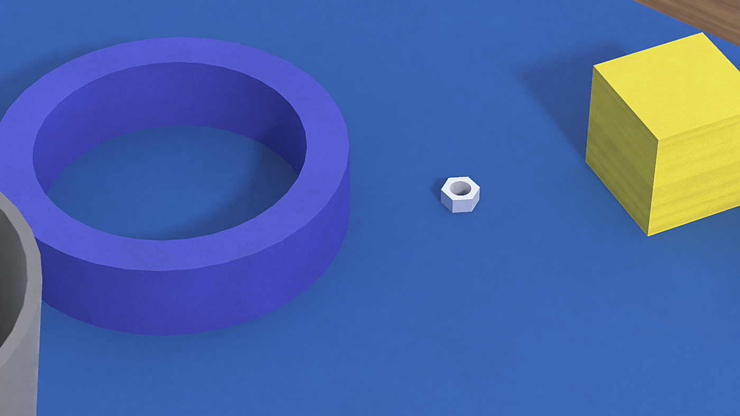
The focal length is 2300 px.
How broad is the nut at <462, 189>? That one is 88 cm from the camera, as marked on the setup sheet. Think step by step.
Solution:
Depth ≈ 88.0 cm (as stated)
Edge pixels: (441, 194), (479, 194)
Size in the image = 479 - 441 = 38 px
Real size = depth × size in the image / focal length = 88.0 × 38 / 2300 = 1.5 cm
